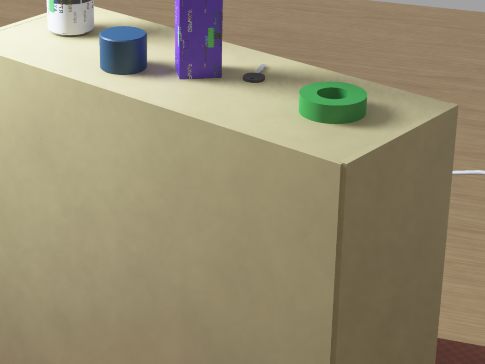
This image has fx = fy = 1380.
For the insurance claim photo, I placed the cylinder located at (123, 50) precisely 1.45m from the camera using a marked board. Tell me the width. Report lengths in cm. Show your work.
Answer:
Distance ~ 145.0 cm (your figure)
Edge pixels: (100, 50), (147, 50)
Size in the image = 147 - 100 = 47 px
Physical size = distance * size in the image / focal length = 145.0 * 47 / 1380 = 4.9 cm
